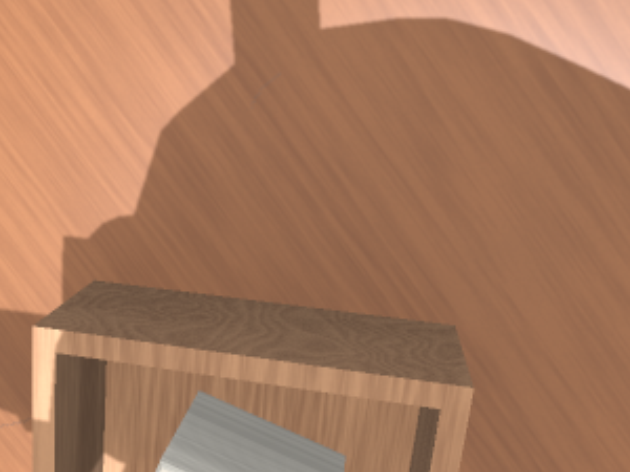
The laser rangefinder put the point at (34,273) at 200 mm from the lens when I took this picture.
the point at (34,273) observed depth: 200 mm
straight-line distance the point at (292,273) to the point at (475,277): 43 mm
